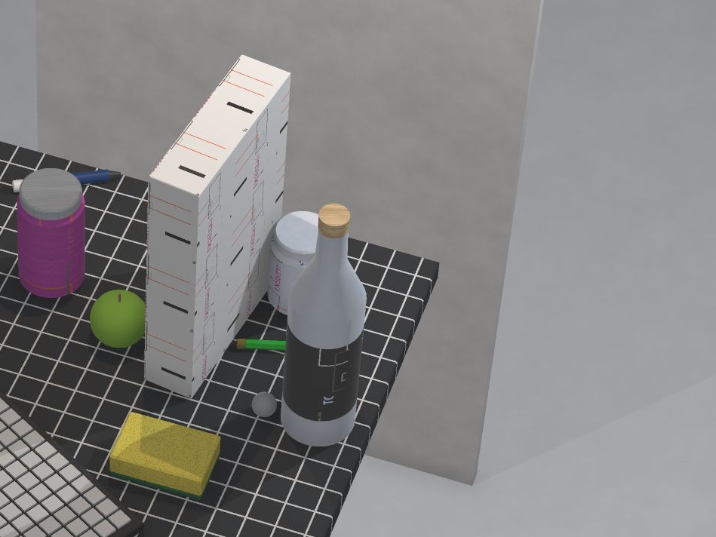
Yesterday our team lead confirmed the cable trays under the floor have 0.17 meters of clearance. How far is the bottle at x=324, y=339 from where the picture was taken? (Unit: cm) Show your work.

Actual size ~ 7.5 cm
Edges: (287, 321), (363, 328)
Apparent size = sqrt((363 - 287)**2 + (328 - 321)**2) = 76 px
Focal length ~ 3150 px
Distance = focal length * actual size / apparent size = 3150 * 7.5 / 76 = 310.9 cm
